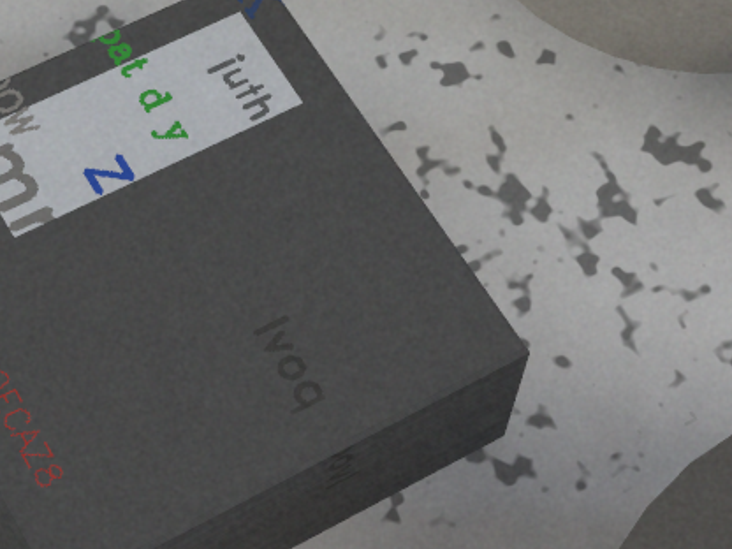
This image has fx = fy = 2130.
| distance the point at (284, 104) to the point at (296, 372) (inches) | 2 |
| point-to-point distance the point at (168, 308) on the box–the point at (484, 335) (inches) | 2 |
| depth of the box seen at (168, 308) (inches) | 12 |
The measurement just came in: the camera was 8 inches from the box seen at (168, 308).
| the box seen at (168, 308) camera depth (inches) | 8 |
